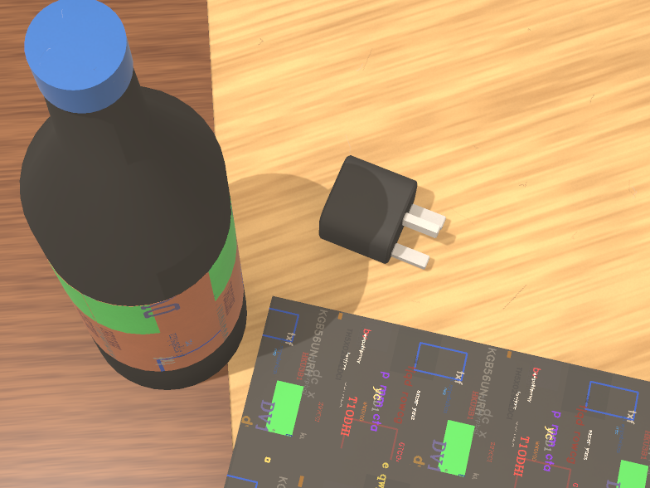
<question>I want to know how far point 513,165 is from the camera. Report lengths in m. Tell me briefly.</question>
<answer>It's about 0.748 m away.</answer>
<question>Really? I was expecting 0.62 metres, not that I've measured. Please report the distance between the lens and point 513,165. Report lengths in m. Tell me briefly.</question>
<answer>It's roughly 0.748 m from the lens.</answer>
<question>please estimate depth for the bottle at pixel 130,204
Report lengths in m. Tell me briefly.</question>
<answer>The depth is 0.504 m.</answer>
